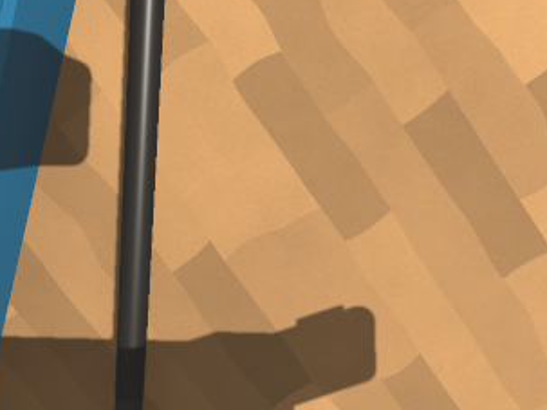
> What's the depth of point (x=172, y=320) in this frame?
190 mm
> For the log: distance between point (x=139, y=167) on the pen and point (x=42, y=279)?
46 mm
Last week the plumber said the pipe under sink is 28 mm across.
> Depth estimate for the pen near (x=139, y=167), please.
176 mm
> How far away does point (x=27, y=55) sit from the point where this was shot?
165 mm
